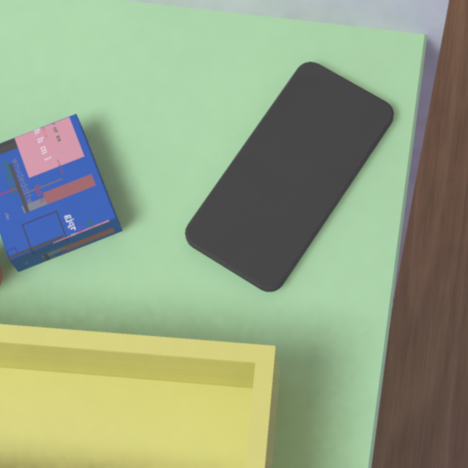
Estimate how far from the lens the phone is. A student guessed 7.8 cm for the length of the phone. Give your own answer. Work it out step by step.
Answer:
Physical size ~ 15.2 cm
Edge pixels: (226, 268), (351, 81)
Size in the image = sqrt((351 - 226)**2 + (268 - 81)**2) = 225 px
Focal length ~ 1290 px
Distance from the camera = focal length * physical size / size in the image = 1290 * 15.2 / 225 = 87.1 cm
